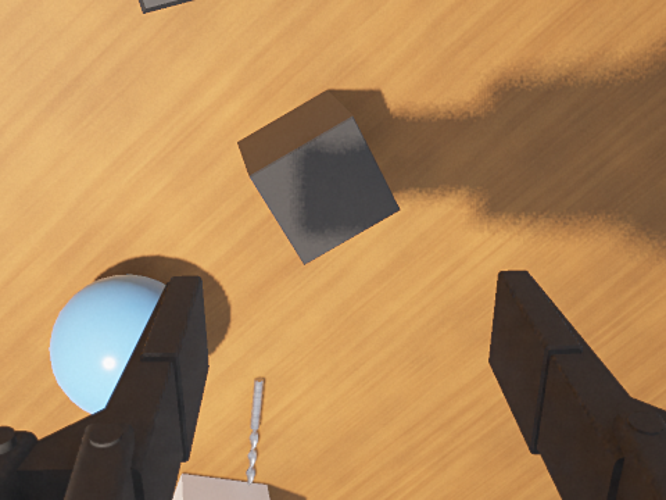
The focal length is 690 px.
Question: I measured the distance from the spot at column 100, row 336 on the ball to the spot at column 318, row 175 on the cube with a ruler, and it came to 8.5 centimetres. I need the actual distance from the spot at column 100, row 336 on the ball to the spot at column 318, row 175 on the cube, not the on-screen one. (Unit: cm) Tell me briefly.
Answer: According to the information above, 8.5 centimetres.

